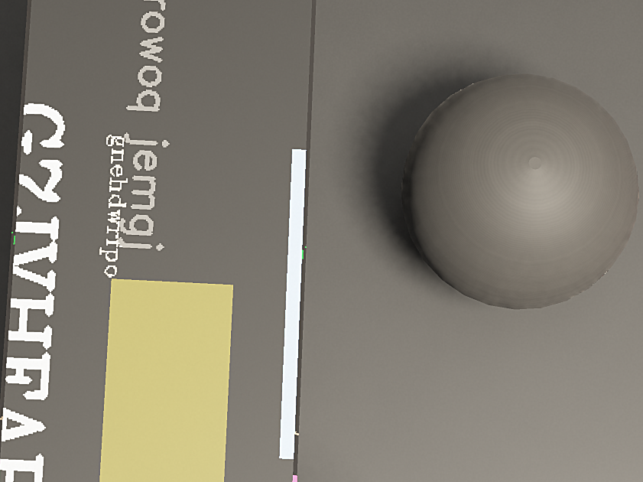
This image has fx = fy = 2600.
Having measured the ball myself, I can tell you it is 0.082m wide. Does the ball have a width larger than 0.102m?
nope
